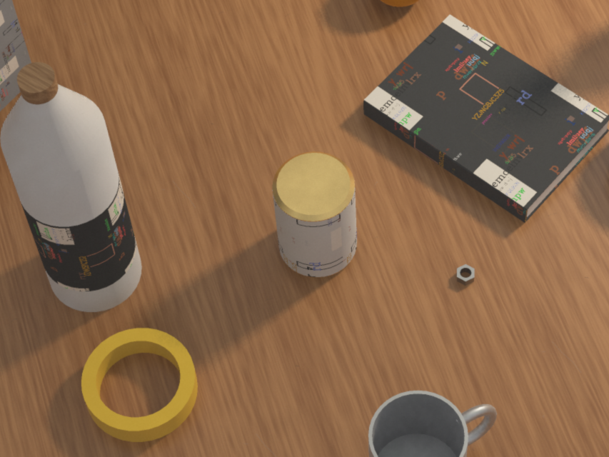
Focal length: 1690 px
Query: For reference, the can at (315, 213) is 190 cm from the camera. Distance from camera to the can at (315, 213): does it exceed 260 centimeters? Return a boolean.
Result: False
